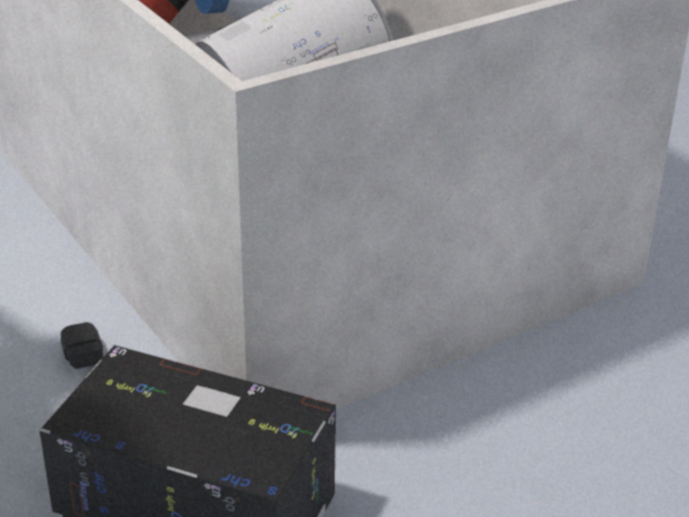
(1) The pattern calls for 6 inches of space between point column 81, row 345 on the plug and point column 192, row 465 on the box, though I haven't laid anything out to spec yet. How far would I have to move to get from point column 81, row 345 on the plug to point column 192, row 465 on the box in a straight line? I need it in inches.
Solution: 7 inches
